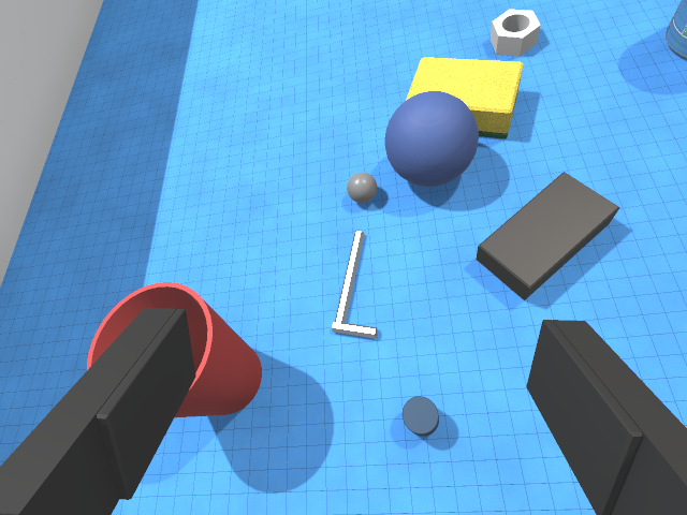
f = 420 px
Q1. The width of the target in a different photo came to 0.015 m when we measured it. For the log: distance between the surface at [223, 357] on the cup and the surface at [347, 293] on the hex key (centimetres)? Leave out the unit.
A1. 11.3

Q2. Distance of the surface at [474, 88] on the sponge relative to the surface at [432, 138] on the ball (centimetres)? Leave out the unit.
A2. 9.2

